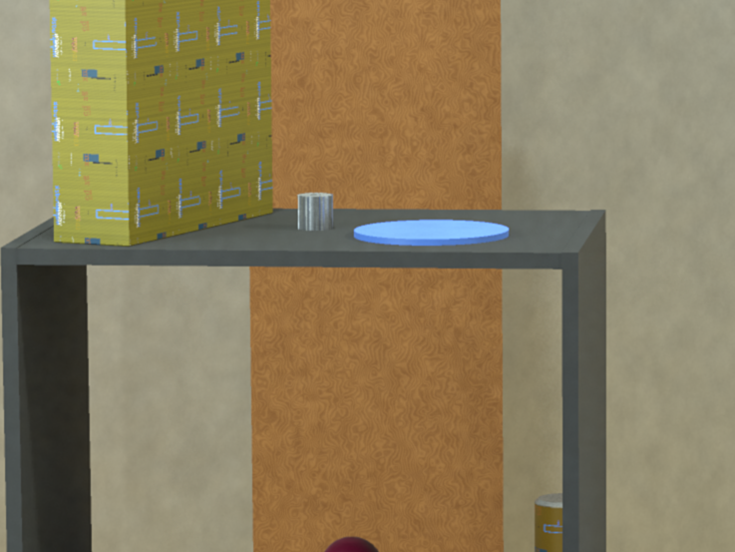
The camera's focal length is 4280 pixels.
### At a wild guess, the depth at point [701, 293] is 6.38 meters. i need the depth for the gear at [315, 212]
About 2.79 meters

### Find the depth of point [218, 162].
About 2.82 meters

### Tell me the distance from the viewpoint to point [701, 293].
About 7.08 meters

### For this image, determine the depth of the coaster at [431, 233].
About 2.74 meters

